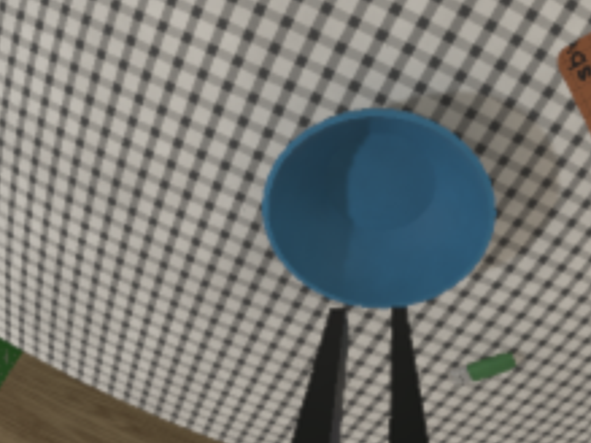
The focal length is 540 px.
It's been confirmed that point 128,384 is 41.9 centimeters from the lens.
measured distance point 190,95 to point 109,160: 6.9 centimeters
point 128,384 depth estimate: 41.9 centimeters
